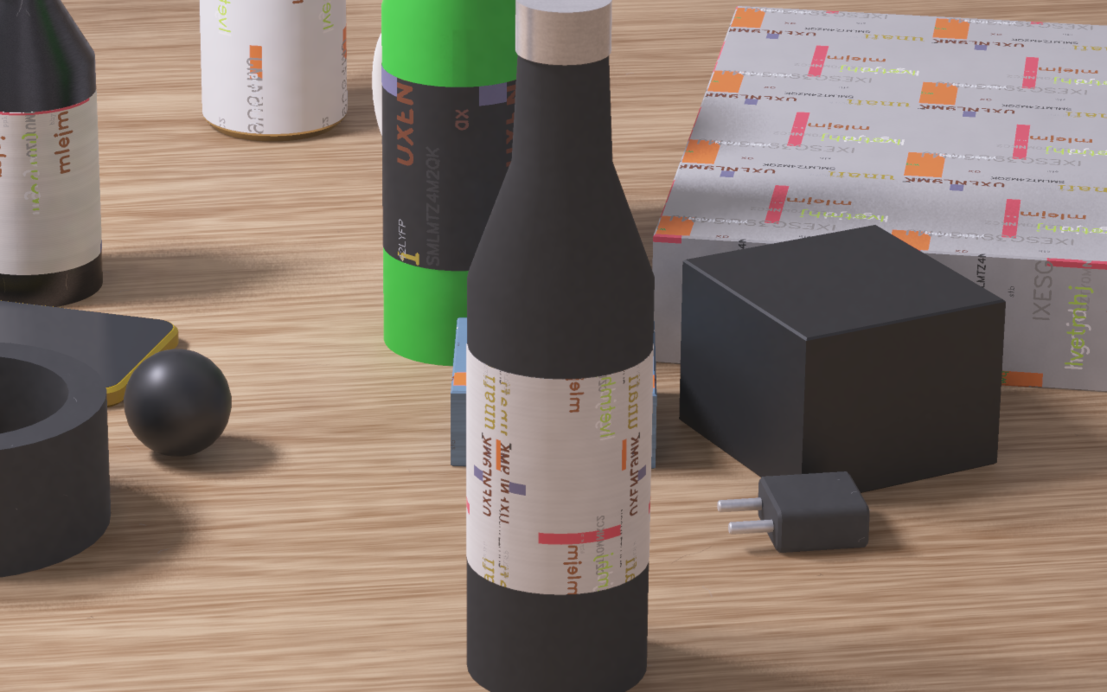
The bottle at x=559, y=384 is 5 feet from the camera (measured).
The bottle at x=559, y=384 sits 5 feet from the camera.
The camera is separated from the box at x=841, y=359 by 6 feet.
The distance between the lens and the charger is 6 feet.
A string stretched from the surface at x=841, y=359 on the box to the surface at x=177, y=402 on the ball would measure 1 foot.
